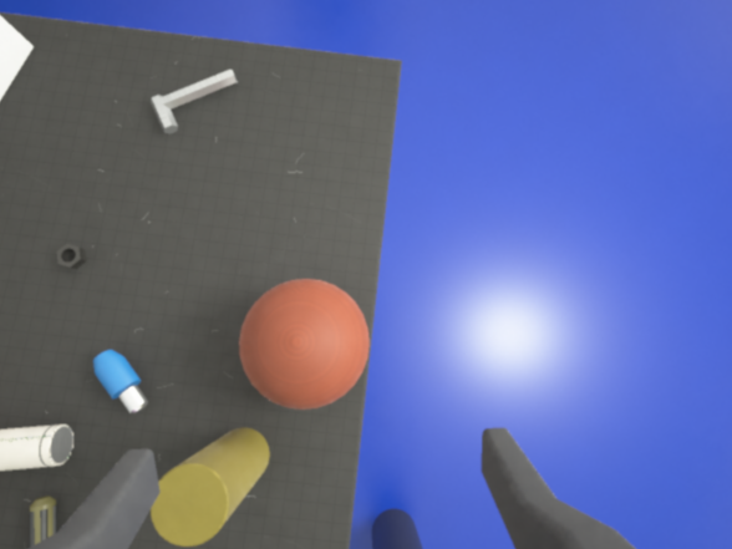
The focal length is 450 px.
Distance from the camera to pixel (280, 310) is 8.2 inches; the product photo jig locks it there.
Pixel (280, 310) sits 8.2 inches from the camera.
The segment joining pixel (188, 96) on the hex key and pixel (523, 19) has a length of 42.3 inches.
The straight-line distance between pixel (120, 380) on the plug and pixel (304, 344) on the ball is 4.7 inches.
